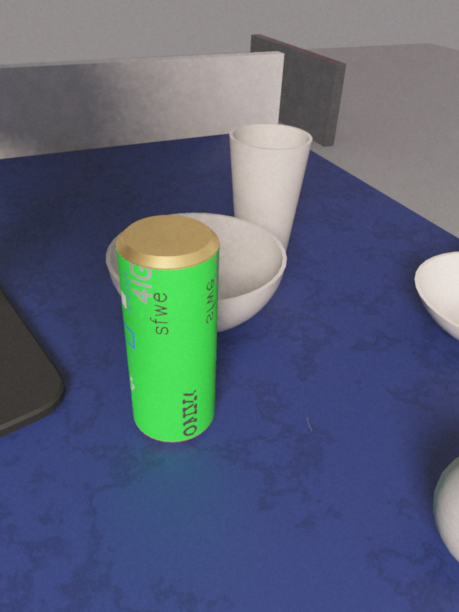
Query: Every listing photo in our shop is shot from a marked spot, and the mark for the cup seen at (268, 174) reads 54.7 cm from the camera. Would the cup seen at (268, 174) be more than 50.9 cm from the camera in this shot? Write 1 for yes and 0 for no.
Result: 1
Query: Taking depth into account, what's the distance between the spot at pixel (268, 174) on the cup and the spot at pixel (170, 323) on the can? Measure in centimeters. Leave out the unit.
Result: 28.2
